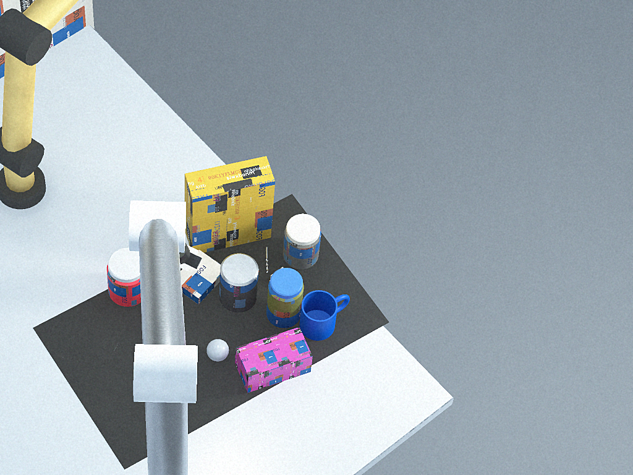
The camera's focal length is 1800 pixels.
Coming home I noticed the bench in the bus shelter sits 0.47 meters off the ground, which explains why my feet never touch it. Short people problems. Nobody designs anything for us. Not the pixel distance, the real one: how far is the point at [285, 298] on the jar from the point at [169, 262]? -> About 0.49 meters
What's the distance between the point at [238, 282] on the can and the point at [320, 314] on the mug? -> About 0.19 meters
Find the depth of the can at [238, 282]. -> About 3.44 meters
